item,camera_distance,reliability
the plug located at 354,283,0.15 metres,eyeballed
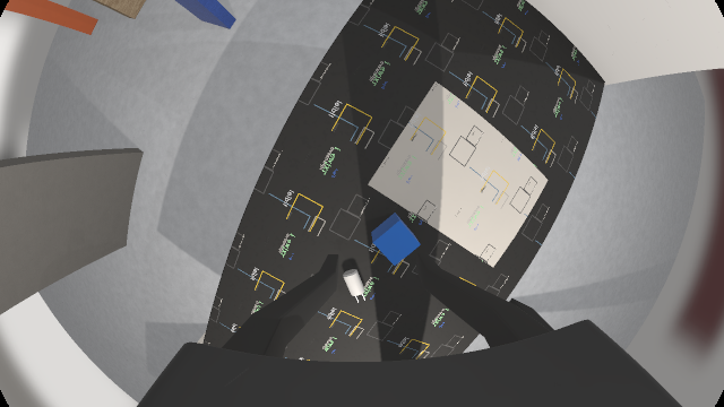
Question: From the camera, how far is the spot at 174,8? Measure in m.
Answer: 1.04 metres

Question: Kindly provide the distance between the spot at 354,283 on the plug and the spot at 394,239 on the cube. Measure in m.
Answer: 0.11 metres

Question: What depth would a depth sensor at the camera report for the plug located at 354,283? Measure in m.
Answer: 0.42 metres

